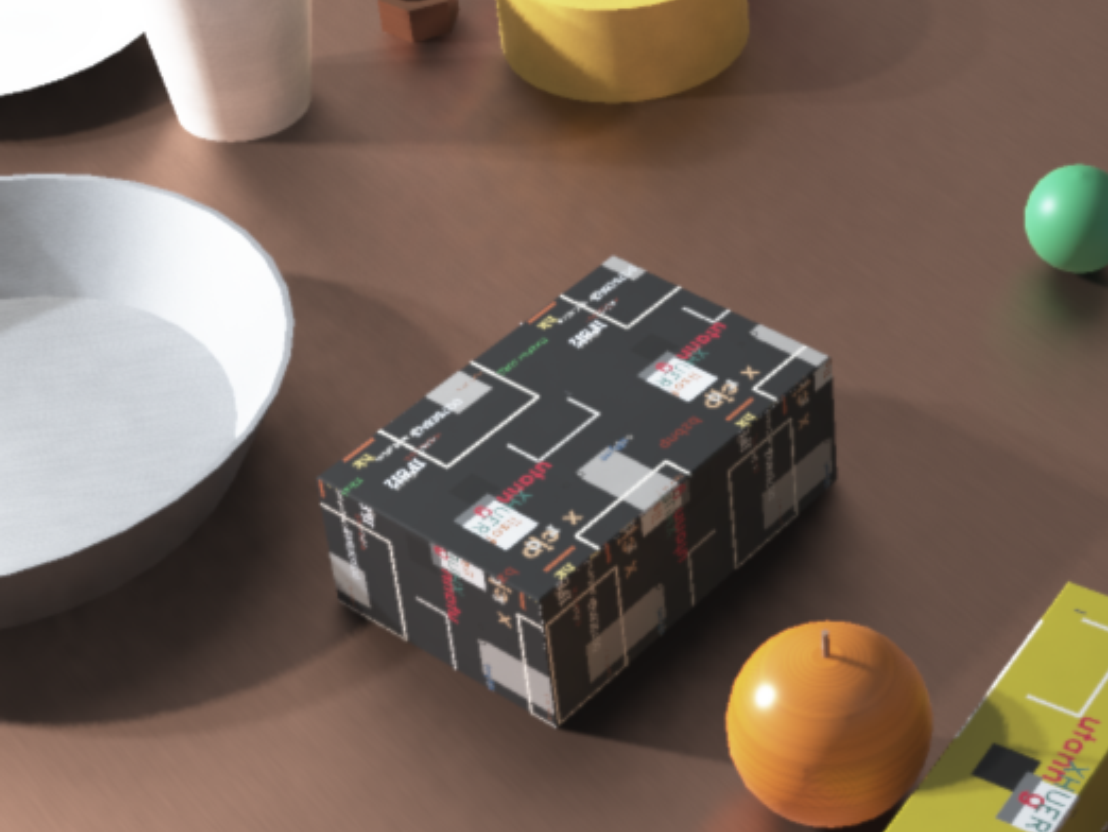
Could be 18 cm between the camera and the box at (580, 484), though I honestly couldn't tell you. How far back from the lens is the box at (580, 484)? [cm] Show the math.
Physical span ≈ 16.7 cm
Edges: (400, 634), (754, 323)
Span in the image = √((754 - 400)² + (634 - 323)²) = 471 px
Focal length ≈ 2970 px
Depth = focal length × physical span / span in the image = 2970 × 16.7 / 471 = 105.3 cm
